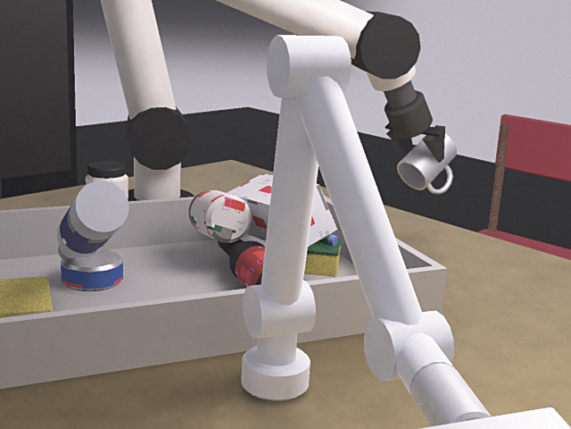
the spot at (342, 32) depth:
136.7 cm
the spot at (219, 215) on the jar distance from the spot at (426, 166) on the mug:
50.4 cm
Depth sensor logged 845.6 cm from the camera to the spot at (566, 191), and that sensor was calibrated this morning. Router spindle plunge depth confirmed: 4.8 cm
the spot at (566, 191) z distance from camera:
845.6 cm
